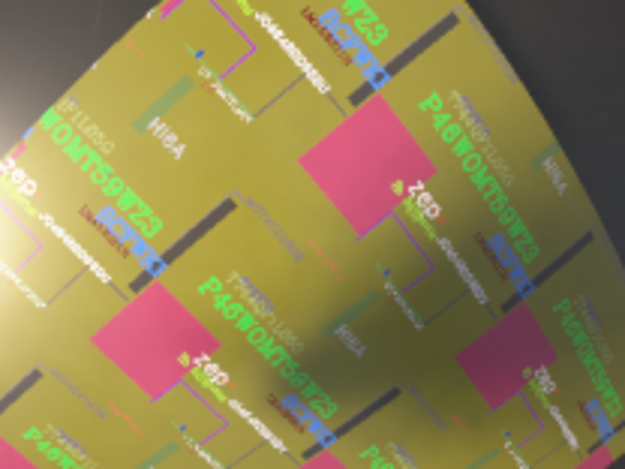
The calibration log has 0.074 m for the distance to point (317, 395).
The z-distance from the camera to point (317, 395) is 0.074 m.
